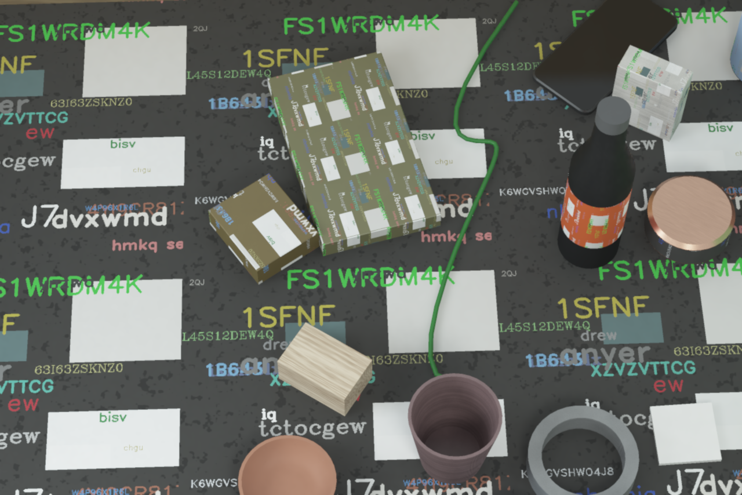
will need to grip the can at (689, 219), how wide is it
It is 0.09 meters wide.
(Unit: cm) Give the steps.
Actual size ≈ 9.0 cm (given)
No estimate is needed, so the answer is 9.0 cm.
